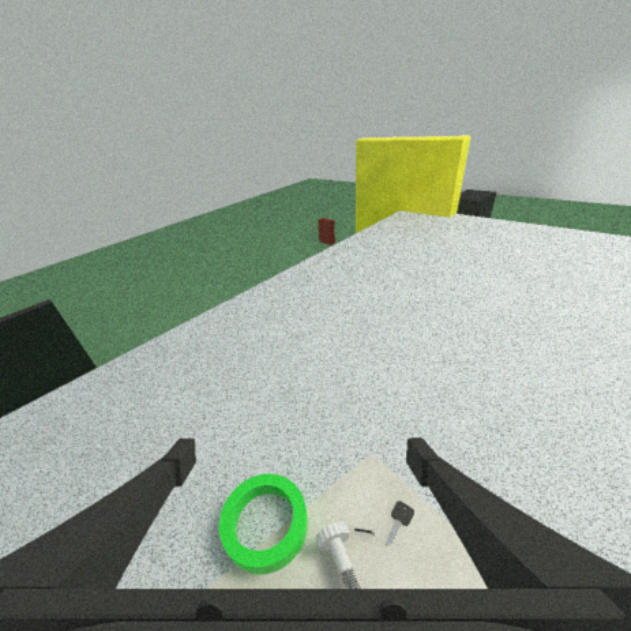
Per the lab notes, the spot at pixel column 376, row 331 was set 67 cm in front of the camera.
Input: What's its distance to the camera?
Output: 67 cm
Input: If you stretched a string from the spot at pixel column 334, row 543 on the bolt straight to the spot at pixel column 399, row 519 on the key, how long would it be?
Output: approx. 8.6 cm
